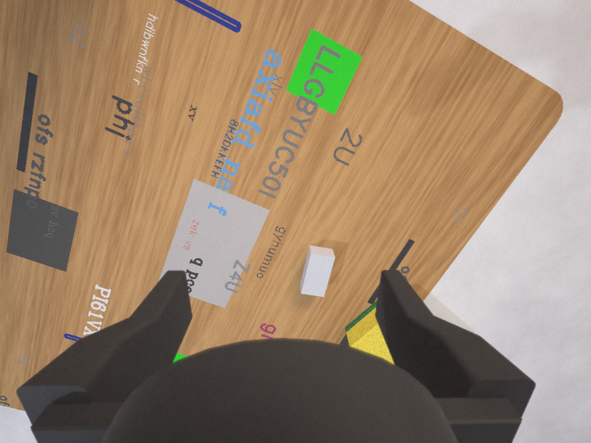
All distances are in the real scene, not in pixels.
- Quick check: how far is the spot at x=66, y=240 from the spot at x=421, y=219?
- Estimated: 30.9 centimeters.
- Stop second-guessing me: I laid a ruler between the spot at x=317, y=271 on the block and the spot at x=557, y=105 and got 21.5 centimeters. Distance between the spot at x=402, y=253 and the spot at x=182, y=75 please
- 21.9 centimeters
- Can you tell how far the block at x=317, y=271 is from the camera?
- That's 24.8 centimeters.
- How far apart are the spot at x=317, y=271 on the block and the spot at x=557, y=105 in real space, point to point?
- It comes to 21.5 centimeters.
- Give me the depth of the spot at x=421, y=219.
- 24.9 centimeters.
